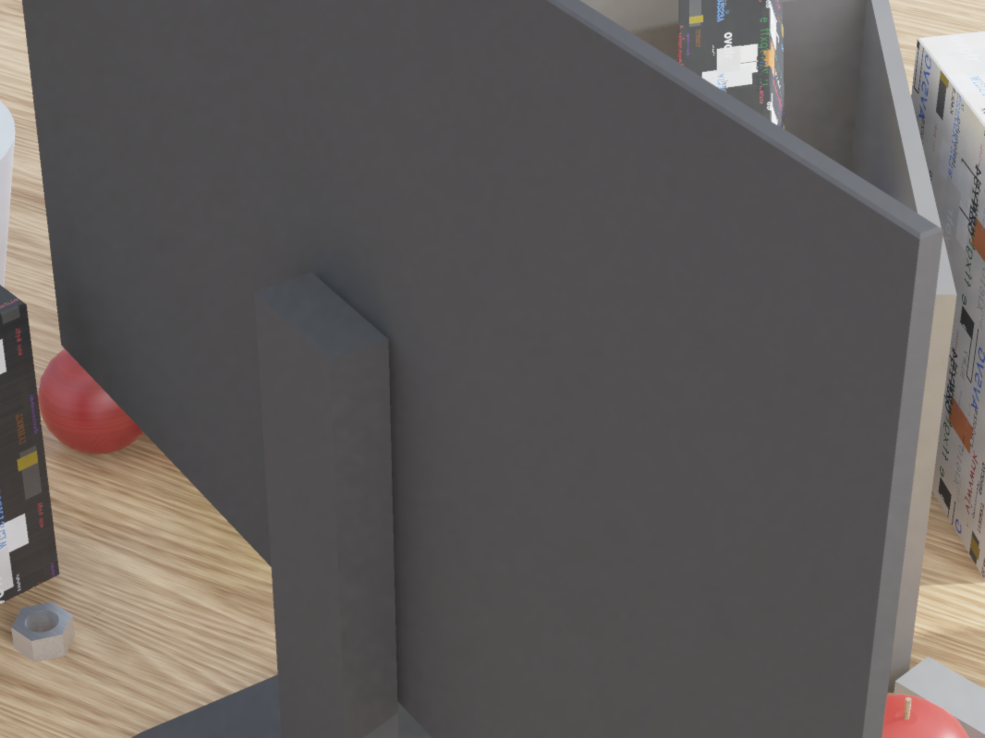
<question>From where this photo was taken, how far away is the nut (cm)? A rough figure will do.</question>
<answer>120 cm</answer>
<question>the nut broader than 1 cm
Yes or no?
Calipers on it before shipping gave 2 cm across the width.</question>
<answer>yes</answer>
